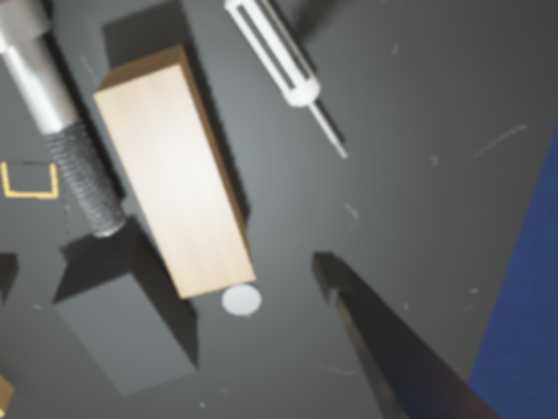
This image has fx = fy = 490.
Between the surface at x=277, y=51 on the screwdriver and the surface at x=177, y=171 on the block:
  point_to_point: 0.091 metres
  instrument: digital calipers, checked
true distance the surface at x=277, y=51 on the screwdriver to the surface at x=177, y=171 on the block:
0.091 metres
